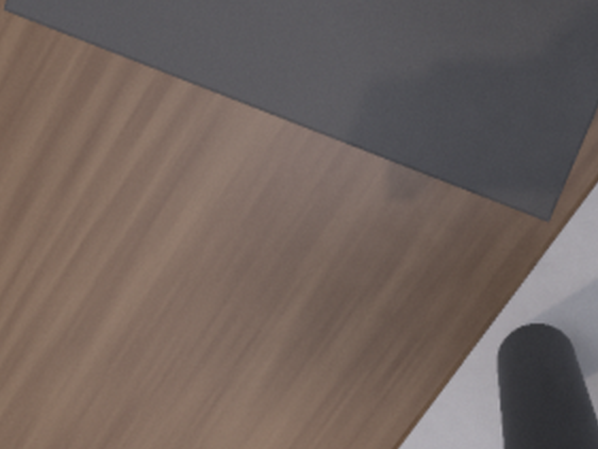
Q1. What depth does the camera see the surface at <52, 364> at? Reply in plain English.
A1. The surface at <52, 364> sits 9.9 inches from the camera.

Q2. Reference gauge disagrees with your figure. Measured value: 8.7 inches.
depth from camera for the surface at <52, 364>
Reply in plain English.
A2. Along the camera's viewing axis, the surface at <52, 364> is 8.7 inches out.

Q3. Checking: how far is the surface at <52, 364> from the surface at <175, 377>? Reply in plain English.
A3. The distance from the surface at <52, 364> to the surface at <175, 377> is 1.1 inches.

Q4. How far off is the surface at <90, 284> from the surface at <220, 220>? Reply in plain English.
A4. The straight-line distance between the surface at <220, 220> and the surface at <90, 284> is 1.4 inches.

